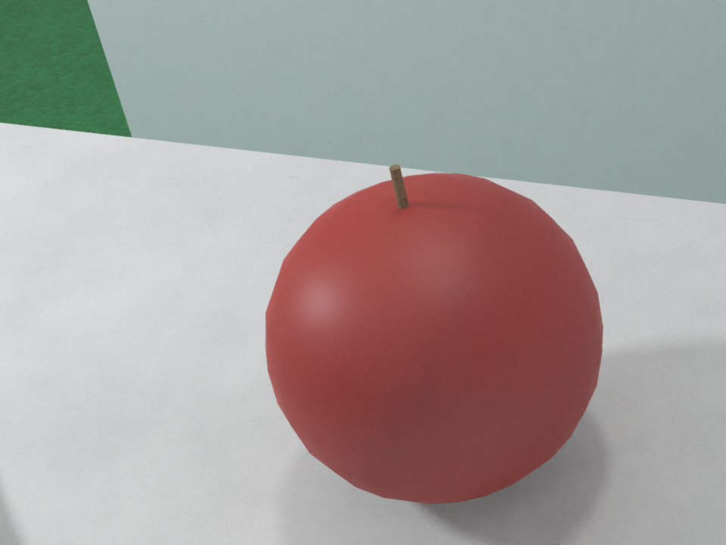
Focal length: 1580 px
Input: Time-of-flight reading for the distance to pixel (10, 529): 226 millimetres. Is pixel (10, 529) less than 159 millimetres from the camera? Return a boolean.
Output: False
